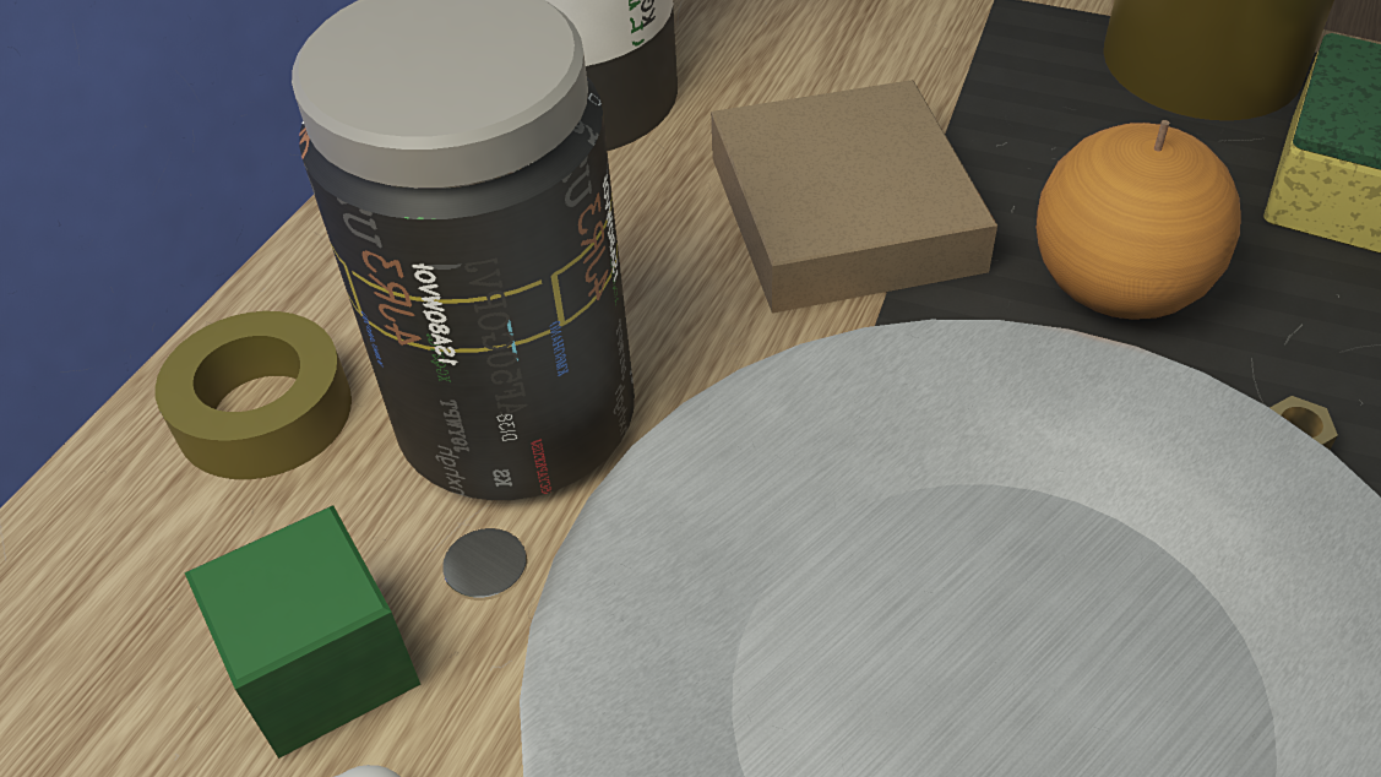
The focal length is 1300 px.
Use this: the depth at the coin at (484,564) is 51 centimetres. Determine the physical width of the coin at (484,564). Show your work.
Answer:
Distance = 51.0 cm (as stated)
Edges: (442, 564), (526, 564)
Size in the image = 526 - 442 = 84 px
Actual size = distance × size in the image / focal length = 51.0 × 84 / 1300 = 3.3 cm
